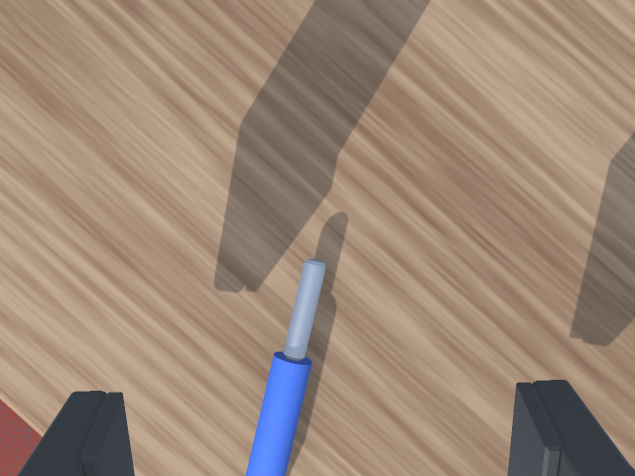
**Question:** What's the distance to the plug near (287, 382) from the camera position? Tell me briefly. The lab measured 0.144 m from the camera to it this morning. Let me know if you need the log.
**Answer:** The depth is 0.144 m.

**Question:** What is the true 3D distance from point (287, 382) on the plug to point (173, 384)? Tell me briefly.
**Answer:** It comes to 0.026 m.

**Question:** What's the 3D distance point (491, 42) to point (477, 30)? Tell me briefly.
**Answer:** It comes to 0.003 m.

